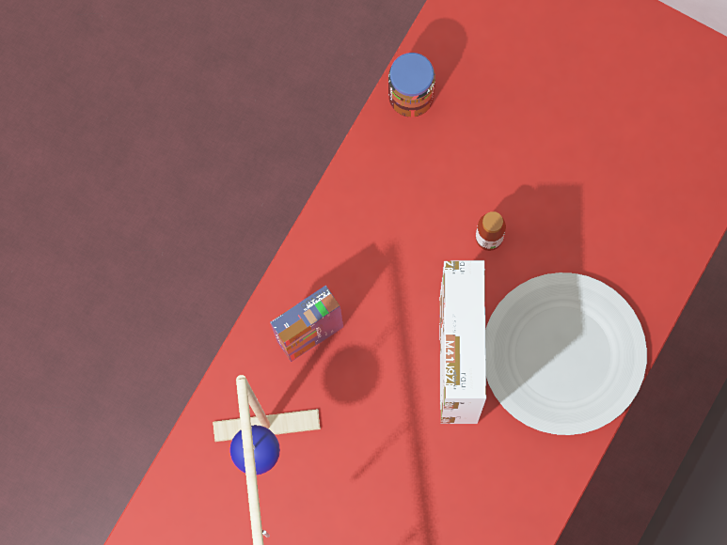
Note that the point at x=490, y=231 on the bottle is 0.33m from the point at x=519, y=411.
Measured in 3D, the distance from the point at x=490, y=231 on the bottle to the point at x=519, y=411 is 0.33m.
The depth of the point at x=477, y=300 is 3.02m.
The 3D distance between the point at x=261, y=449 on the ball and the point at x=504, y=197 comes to 0.79m.
